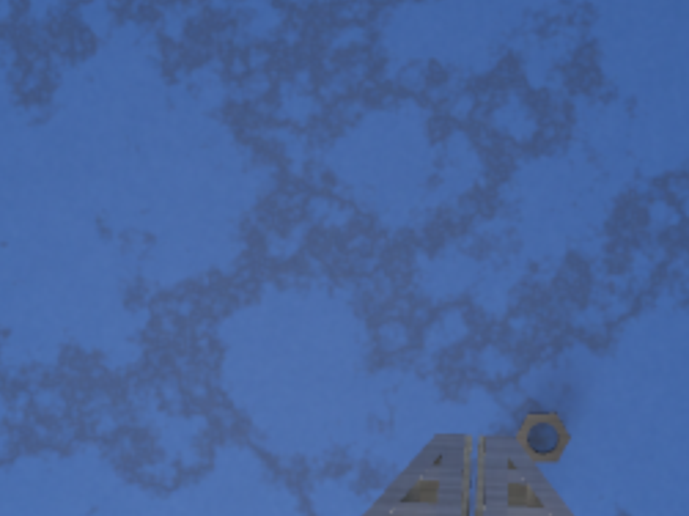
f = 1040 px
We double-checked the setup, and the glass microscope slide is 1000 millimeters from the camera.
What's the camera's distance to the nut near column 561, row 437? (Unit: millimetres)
267
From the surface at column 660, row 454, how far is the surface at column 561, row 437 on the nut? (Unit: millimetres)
28
